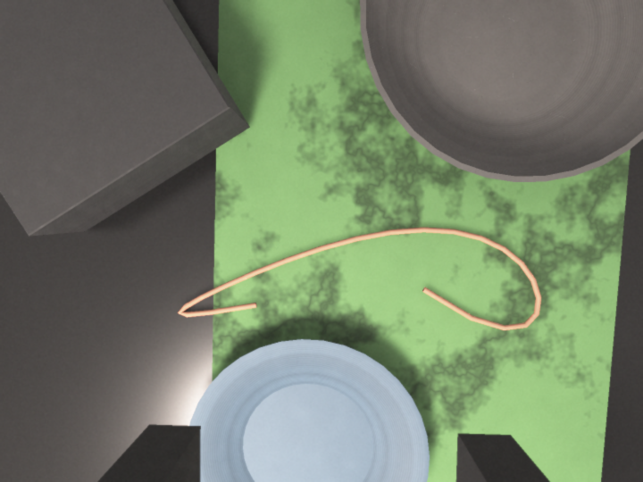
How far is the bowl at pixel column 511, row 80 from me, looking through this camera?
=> 250 mm
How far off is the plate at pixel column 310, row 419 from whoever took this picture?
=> 268 mm
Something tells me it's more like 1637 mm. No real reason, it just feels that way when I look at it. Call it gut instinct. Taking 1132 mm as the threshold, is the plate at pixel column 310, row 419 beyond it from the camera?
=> no
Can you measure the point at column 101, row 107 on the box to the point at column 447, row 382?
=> 250 mm
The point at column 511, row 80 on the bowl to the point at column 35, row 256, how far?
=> 310 mm
